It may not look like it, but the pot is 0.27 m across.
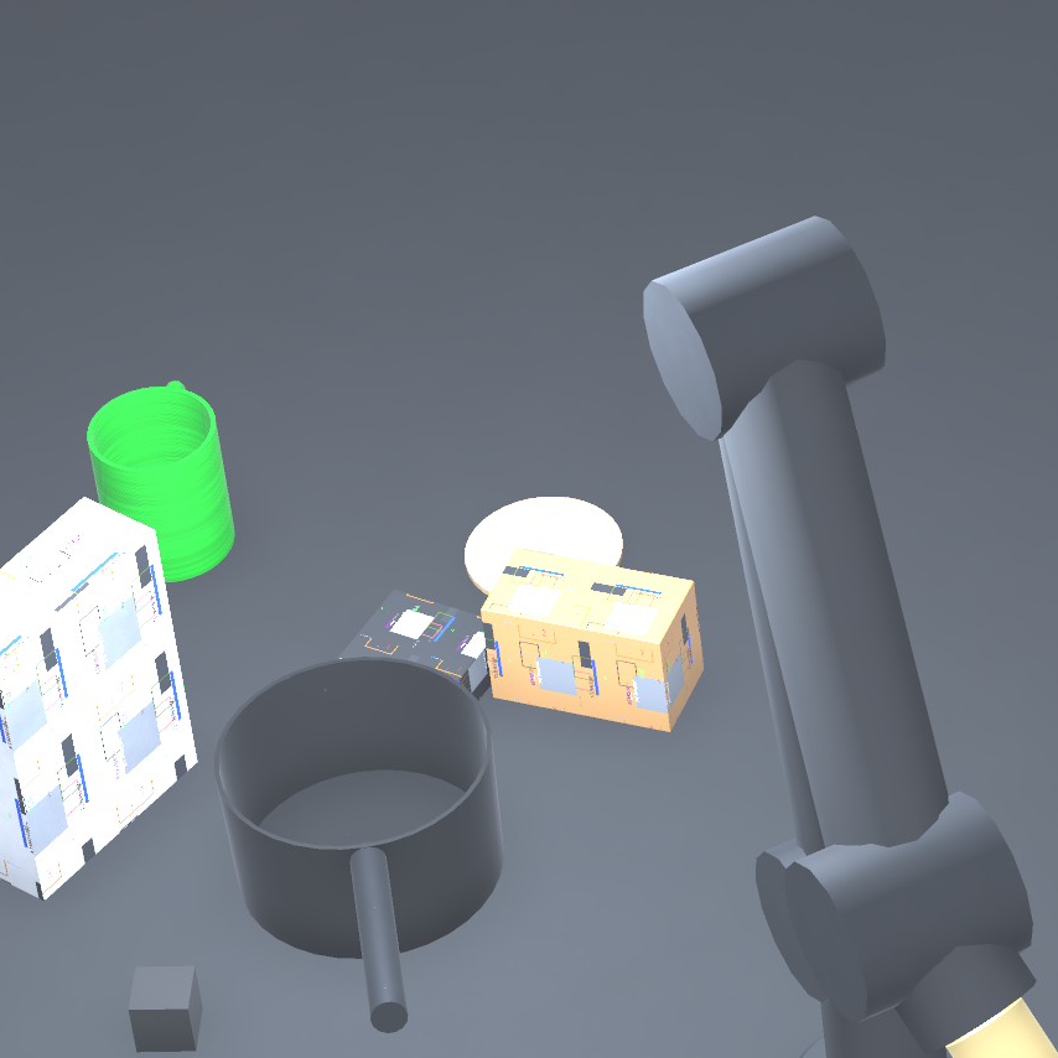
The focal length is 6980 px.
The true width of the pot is 0.27 m.
